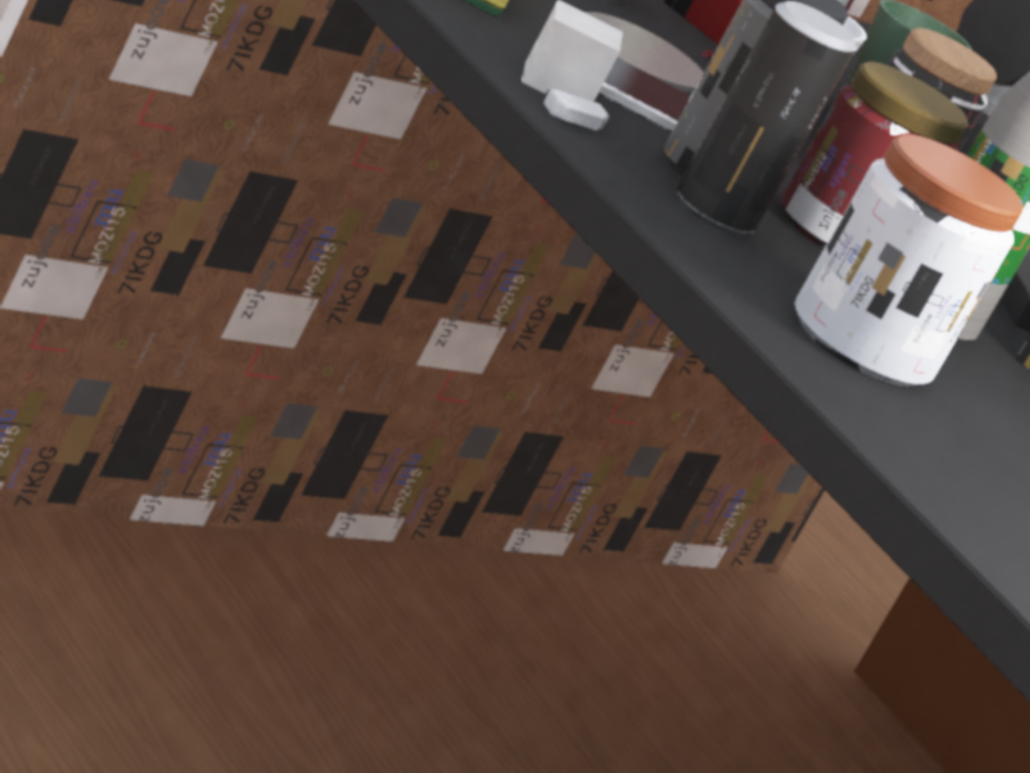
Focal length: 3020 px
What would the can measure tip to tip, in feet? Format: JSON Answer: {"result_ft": 0.5}
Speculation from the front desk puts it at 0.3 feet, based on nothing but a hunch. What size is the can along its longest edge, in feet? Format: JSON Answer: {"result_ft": 0.5}
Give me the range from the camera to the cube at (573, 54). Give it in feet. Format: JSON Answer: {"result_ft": 6}
